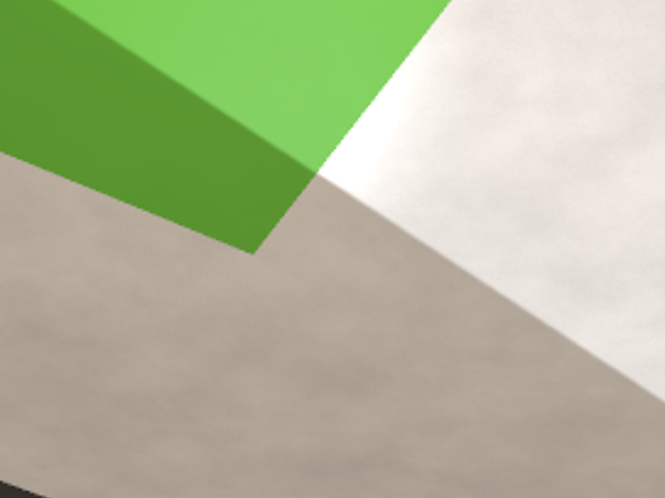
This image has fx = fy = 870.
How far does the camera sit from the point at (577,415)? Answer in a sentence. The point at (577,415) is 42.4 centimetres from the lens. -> It's 42.4 centimetres away.
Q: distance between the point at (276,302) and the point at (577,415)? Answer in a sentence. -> I get 16.5 centimetres.
